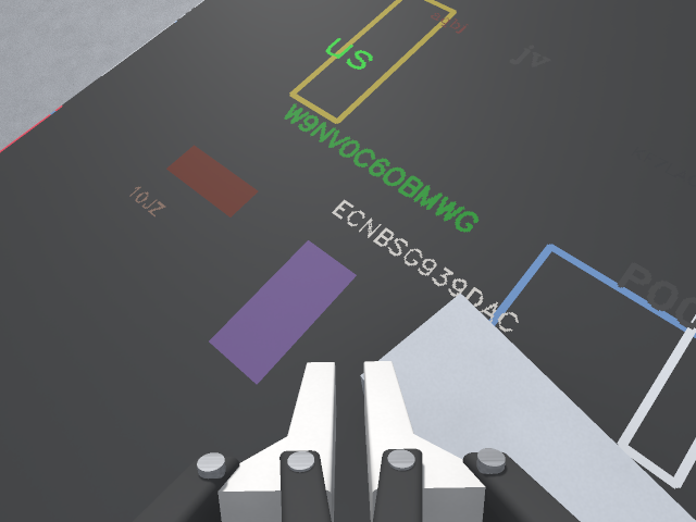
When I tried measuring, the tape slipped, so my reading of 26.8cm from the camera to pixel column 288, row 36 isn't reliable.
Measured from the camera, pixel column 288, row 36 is 23.5cm away.
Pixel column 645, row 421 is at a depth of 15.1cm.
